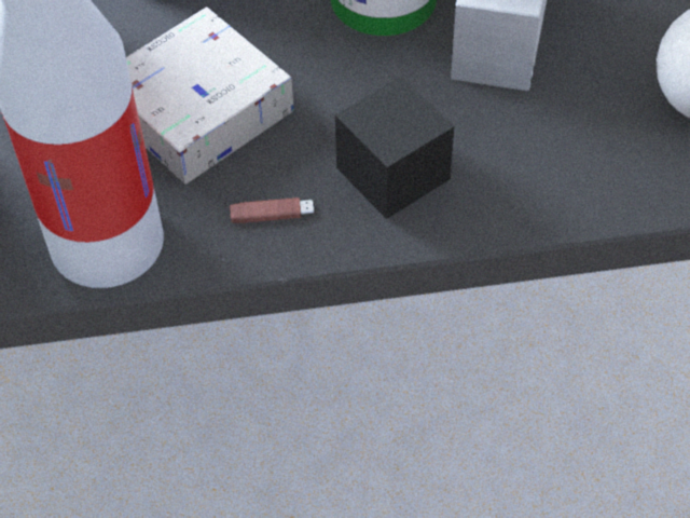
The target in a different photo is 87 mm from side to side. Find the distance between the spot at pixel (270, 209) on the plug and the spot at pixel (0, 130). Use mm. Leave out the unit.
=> 166
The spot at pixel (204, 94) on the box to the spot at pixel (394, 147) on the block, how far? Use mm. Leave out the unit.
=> 115
